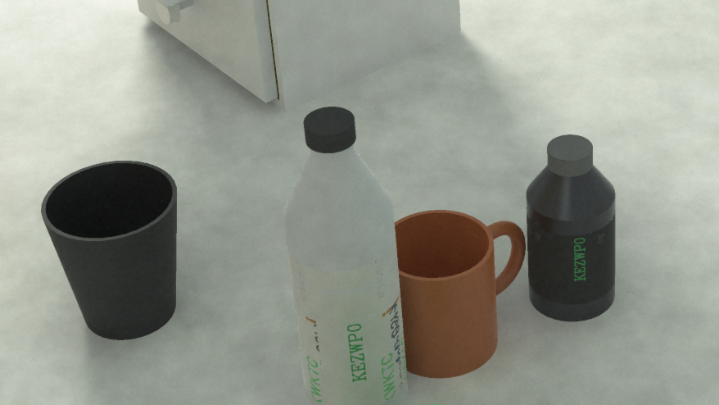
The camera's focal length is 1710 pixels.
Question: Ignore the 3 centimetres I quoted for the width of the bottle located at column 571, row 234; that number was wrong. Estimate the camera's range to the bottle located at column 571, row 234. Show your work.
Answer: Physical span ≈ 5.9 cm
Edge pixels: (526, 227), (615, 227)
Span in the image = 615 − 526 = 89 px
Distance = focal length × physical span / span in the image = 1710 × 5.9 / 89 = 113.4 cm
